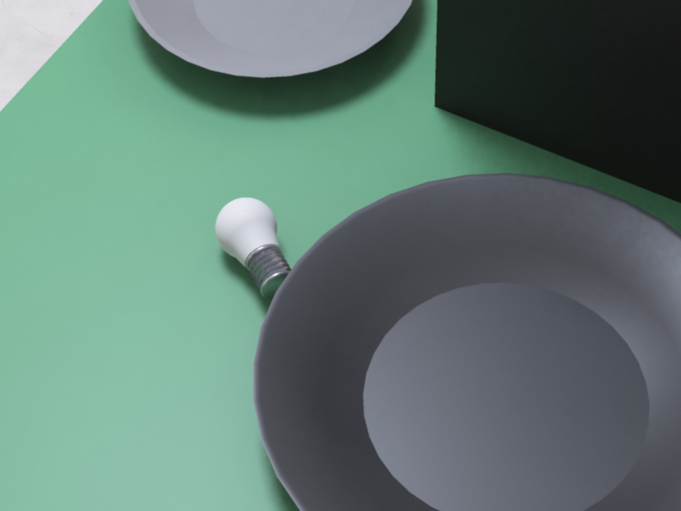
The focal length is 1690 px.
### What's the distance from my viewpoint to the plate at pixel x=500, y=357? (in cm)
71.2 cm, roughly.

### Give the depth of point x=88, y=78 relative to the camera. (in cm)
81.8 cm, roughly.

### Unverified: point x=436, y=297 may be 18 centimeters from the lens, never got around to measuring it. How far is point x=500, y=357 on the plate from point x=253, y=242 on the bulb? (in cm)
I'd say 11.6 cm.

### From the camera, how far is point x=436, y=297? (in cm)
Its depth is about 73.1 cm.

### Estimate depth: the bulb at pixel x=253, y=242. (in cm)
The depth is 72.8 cm.

